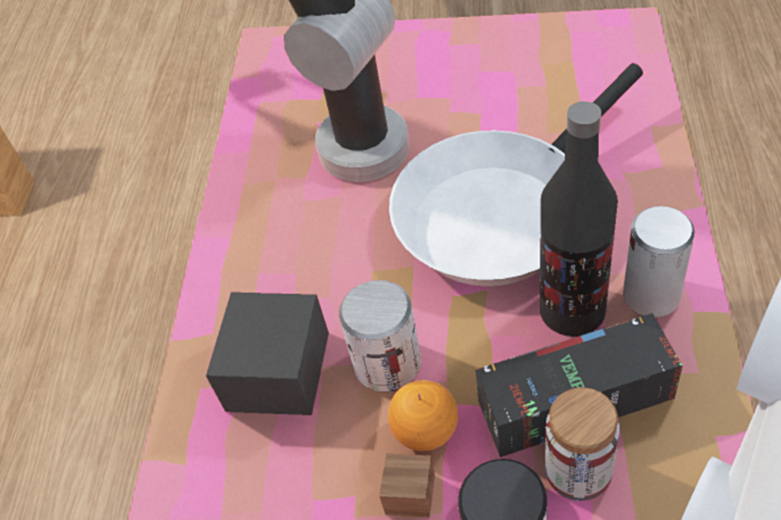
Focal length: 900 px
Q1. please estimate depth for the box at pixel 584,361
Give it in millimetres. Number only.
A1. 903

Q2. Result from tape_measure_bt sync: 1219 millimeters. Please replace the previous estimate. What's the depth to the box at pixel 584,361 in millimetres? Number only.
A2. 1219

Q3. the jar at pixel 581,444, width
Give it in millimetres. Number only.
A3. 86

